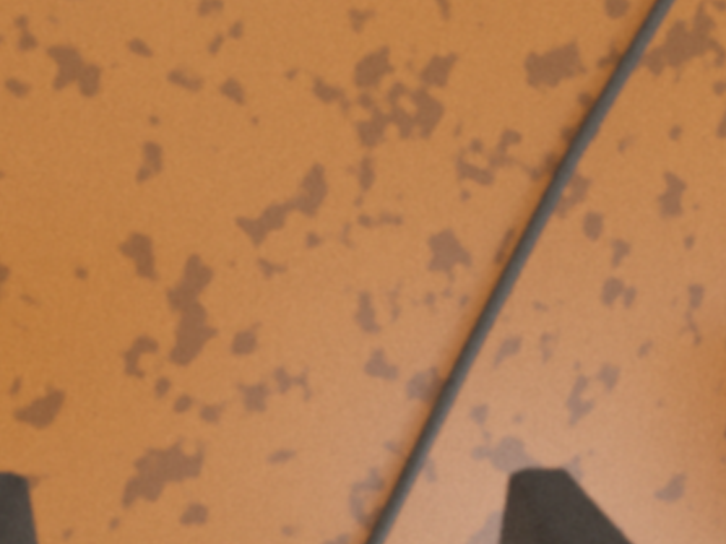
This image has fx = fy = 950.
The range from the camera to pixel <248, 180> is 0.185 m.
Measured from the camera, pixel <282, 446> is 0.195 m away.
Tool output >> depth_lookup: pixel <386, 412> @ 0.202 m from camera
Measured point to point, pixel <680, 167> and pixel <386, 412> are 0.085 m apart.
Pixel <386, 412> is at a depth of 0.202 m.
